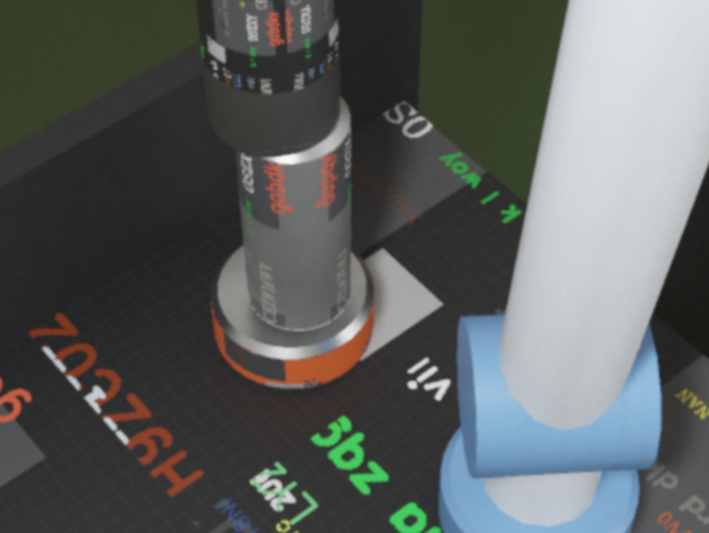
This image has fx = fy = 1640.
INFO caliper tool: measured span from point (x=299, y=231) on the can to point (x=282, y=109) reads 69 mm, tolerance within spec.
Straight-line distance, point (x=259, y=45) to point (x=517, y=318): 129 mm.
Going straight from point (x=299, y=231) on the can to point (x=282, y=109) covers 69 mm.
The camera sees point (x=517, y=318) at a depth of 534 mm.
